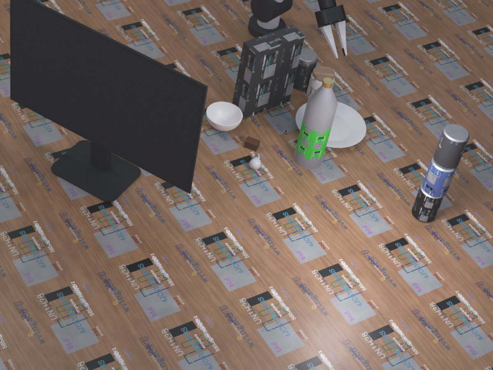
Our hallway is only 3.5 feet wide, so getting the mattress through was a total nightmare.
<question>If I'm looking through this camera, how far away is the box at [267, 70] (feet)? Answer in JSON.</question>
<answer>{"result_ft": 11}</answer>
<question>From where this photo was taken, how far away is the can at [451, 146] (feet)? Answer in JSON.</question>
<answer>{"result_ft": 10}</answer>
